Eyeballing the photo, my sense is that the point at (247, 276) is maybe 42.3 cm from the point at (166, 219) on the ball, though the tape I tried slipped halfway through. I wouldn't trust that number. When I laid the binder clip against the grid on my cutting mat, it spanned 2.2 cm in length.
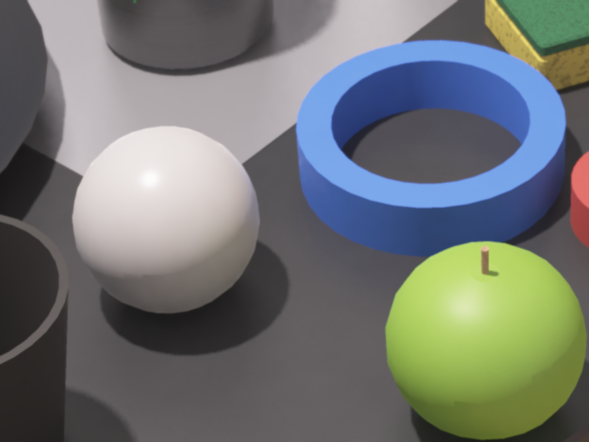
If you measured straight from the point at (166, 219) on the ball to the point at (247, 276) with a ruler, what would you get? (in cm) 6.7
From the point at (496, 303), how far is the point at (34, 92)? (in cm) 24.3
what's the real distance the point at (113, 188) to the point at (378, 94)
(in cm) 15
